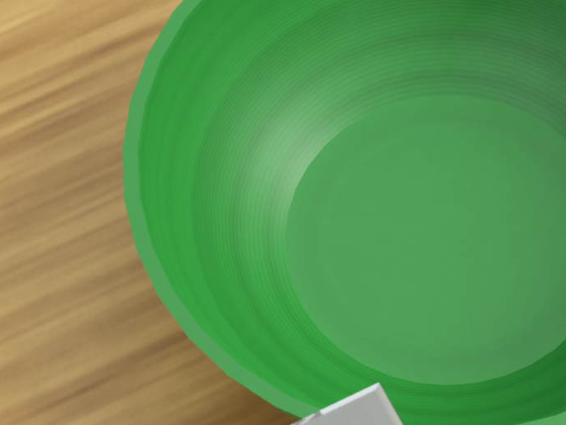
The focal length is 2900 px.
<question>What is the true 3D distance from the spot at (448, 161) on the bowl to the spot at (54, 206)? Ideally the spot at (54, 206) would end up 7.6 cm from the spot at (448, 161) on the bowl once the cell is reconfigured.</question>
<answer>8.2 cm</answer>
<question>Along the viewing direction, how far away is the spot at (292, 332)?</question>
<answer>57.3 cm</answer>
